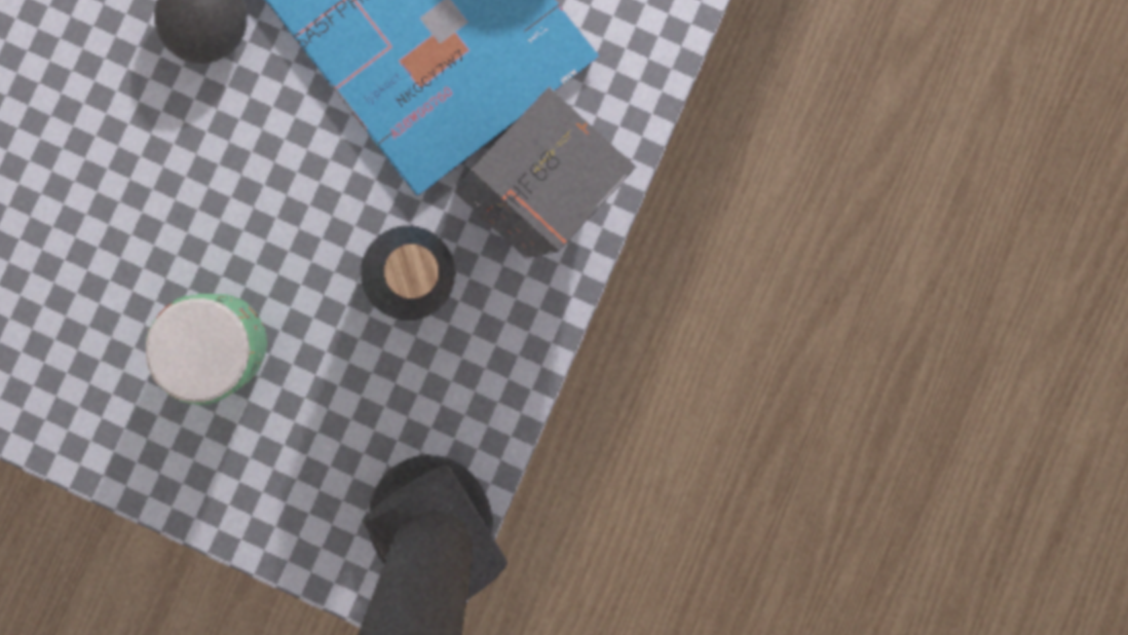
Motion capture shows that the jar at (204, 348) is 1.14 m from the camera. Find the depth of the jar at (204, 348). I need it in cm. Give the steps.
Depth = 114.0 cm (given)
No estimate is needed, so the answer is 114.0 cm.
